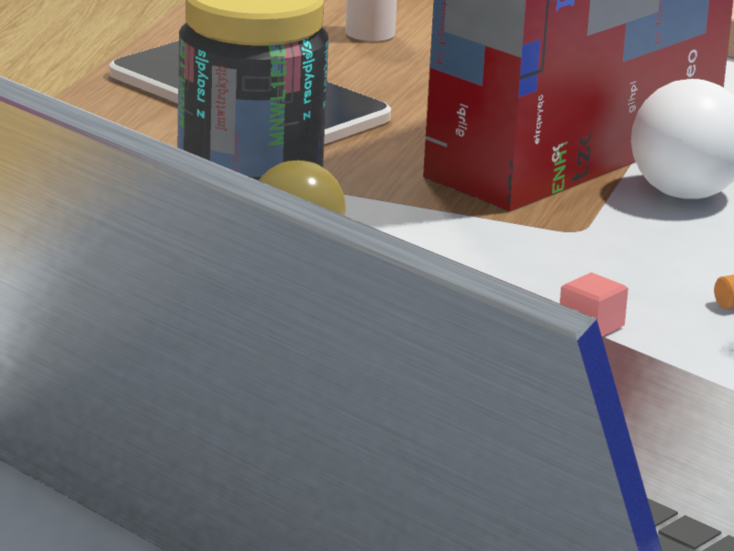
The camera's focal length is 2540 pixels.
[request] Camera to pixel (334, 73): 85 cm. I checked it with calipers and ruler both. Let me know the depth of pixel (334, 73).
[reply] 85 cm
